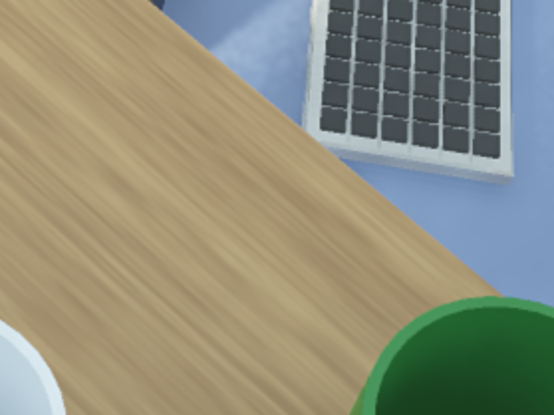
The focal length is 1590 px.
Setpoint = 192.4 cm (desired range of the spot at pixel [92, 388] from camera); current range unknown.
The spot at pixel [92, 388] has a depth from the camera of 46.2 cm.
